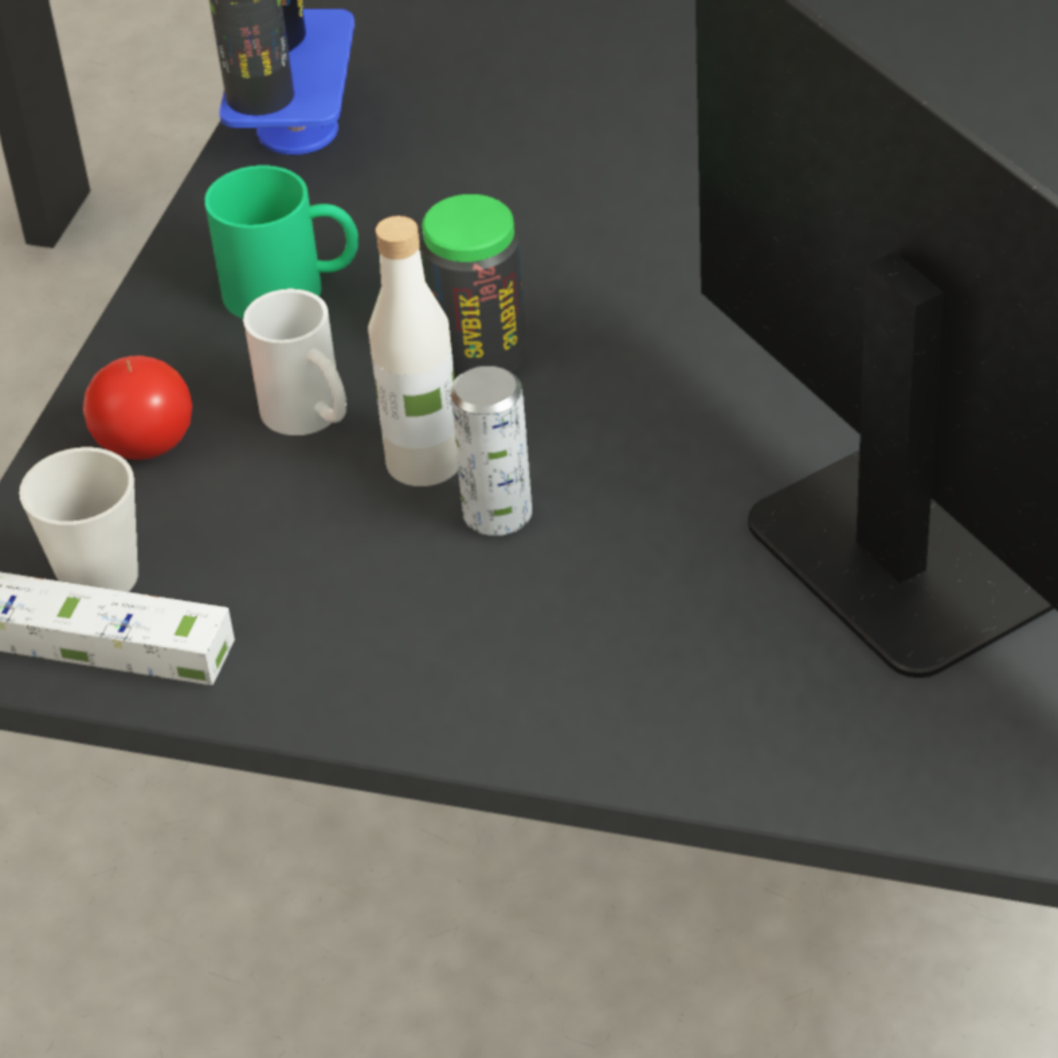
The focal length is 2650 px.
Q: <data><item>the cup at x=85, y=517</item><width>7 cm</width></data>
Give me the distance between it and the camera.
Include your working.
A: Real size ≈ 7.0 cm (as stated)
Endpoints: (31, 523), (134, 518)
Apparent size = √((134 - 31)² + (523 - 518)²) = 103 px
Depth = focal length · real size / apparent size = 2650 · 7.0 / 103 = 180.1 cm
